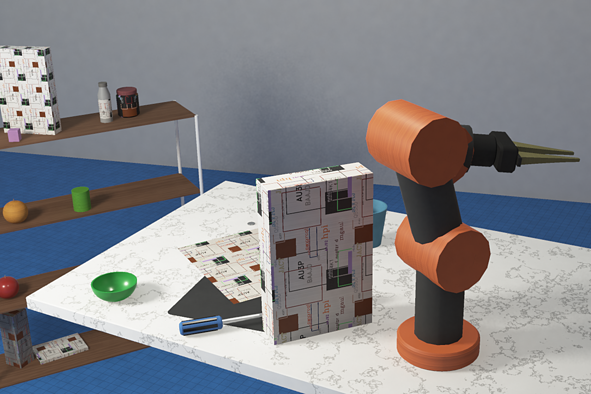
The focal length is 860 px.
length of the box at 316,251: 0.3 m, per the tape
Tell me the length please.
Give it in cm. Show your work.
Actual size: about 30.0 cm, as given
No estimate is needed, so the answer is 30.0 cm.
